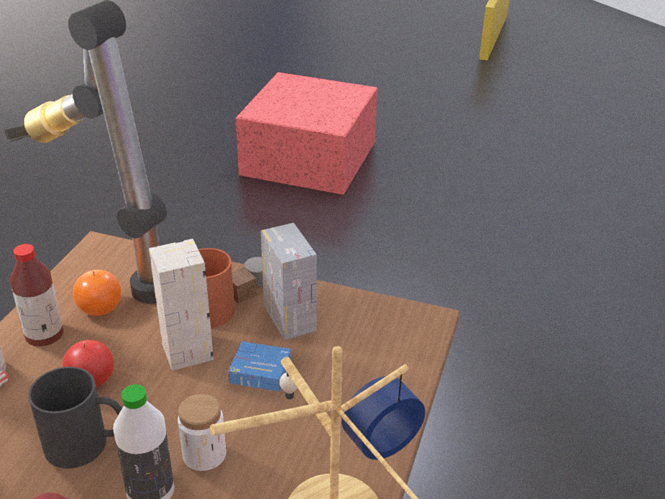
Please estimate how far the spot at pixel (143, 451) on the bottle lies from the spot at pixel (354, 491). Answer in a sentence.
The Euclidean distance from the spot at pixel (143, 451) on the bottle to the spot at pixel (354, 491) measures 0.29 m.
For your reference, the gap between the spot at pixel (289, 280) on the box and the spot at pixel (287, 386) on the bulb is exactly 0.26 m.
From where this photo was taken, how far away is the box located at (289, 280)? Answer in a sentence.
The camera is separated from the box located at (289, 280) by 1.339 m.
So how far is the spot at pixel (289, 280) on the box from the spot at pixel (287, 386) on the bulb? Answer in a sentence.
Measured point to point, the spot at pixel (289, 280) on the box and the spot at pixel (287, 386) on the bulb are 0.26 m apart.
